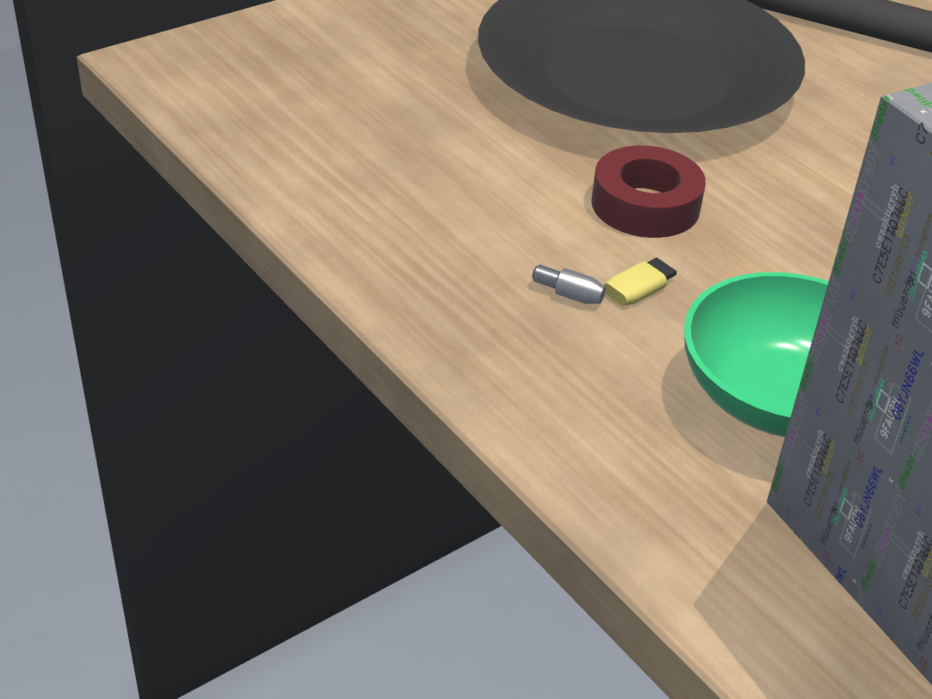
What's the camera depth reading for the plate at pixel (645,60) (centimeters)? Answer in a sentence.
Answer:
The plate at pixel (645,60) sits 85 cm from the camera.
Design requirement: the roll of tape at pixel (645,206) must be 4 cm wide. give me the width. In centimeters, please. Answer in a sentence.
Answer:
The true width of the roll of tape at pixel (645,206) is 5.7 cm.
